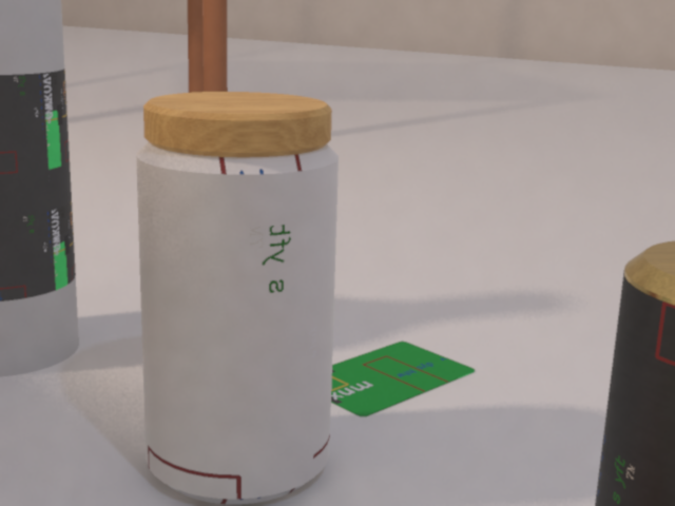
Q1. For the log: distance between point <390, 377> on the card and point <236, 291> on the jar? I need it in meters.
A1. approximately 0.169m

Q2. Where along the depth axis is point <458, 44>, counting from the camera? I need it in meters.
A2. approximately 2.812m

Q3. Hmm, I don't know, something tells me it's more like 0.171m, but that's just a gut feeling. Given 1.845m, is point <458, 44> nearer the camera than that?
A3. no

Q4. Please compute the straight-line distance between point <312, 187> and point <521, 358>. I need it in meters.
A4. approximately 0.224m

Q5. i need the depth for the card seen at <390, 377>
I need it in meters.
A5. approximately 0.473m

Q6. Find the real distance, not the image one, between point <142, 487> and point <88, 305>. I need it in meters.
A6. approximately 0.224m

